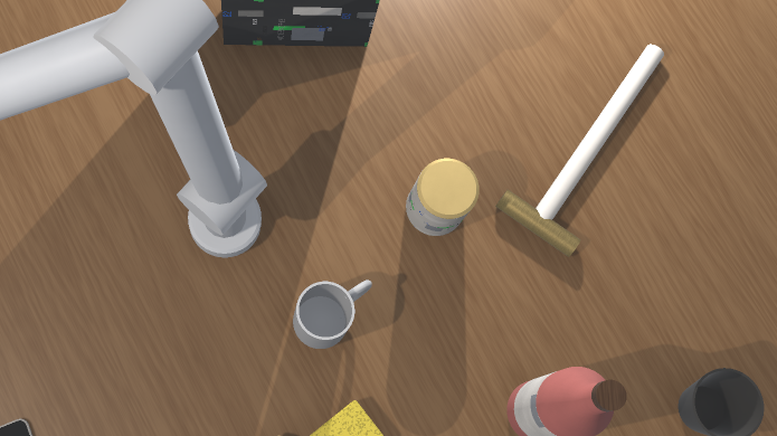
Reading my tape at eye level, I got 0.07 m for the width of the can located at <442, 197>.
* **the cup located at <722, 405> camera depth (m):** 1.45
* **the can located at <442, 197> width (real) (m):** 0.07
